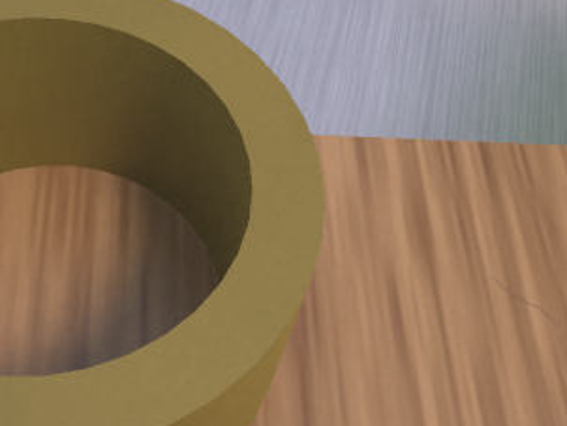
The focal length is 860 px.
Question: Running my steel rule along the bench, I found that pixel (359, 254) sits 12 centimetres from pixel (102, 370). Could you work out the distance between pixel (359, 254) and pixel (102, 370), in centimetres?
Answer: 12

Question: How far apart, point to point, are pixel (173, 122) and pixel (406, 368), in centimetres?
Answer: 9.7

